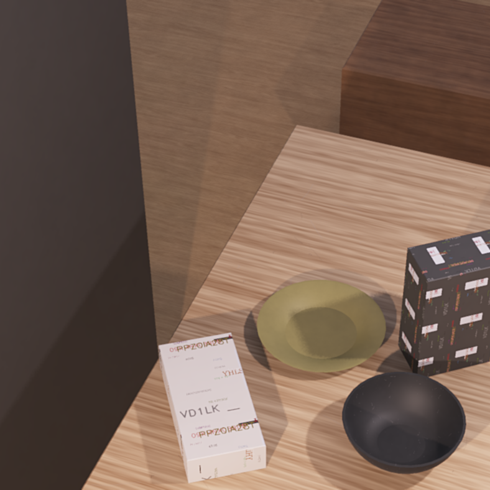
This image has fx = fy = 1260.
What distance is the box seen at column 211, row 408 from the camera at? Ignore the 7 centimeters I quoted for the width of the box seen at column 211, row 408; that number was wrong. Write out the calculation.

Actual size ≈ 8.8 cm
Opposite edges: (172, 416), (250, 397)
Size in pixels = √((250 - 172)² + (416 - 397)²) = 80 px
Depth = focal length × actual size / size in pixels = 1260 × 8.8 / 80 = 138.6 cm
